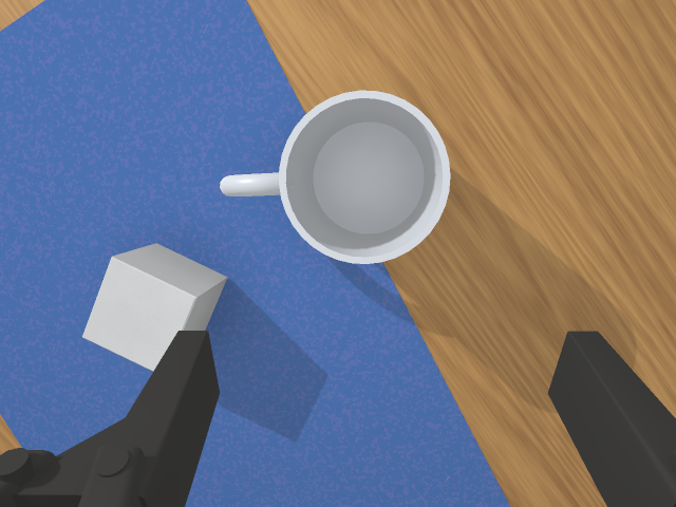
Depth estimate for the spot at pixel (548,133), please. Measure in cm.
25.3 cm
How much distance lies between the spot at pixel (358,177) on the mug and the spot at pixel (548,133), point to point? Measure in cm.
10.9 cm
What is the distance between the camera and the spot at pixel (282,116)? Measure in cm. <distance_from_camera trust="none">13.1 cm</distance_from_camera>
26.4 cm
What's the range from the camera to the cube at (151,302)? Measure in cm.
23.8 cm
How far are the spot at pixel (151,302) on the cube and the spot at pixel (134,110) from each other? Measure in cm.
12 cm
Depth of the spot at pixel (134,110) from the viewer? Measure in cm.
27.2 cm
